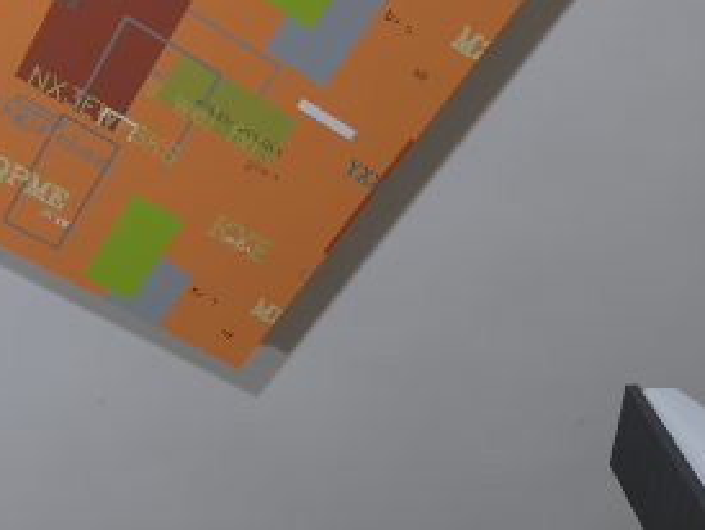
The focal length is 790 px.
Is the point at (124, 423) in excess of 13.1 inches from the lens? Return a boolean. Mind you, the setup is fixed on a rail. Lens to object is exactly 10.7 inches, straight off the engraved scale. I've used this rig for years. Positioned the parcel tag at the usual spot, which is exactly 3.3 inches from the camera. false
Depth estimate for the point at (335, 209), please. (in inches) around 8.8 inches
